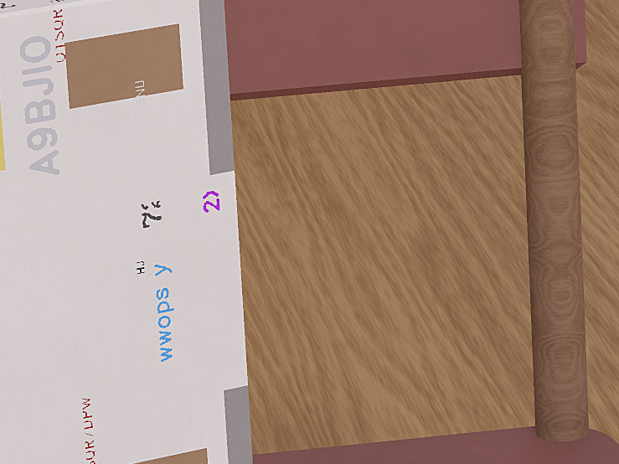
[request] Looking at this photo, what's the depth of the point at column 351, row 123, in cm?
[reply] Along the camera's viewing axis, the point at column 351, row 123 is 456 cm out.
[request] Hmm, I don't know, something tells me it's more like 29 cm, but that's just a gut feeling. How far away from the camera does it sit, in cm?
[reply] Relative to the camera, the point at column 351, row 123 sits at a depth of 456 cm.
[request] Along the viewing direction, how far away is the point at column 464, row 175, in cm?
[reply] The distance from the camera to the point at column 464, row 175 is 435 cm.
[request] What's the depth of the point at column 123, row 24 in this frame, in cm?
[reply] The camera sees the point at column 123, row 24 at a depth of 90 cm.
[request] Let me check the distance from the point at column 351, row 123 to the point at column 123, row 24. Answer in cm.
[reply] The point at column 351, row 123 and the point at column 123, row 24 are 366 cm apart.
